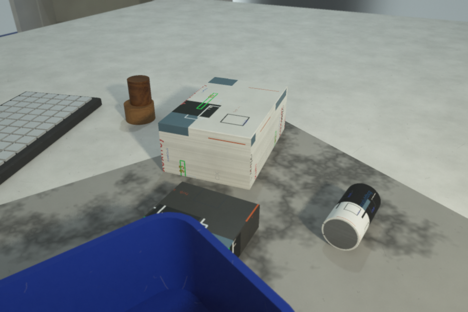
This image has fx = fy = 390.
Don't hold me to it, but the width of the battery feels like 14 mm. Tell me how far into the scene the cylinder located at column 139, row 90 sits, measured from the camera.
526 mm

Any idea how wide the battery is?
31 mm

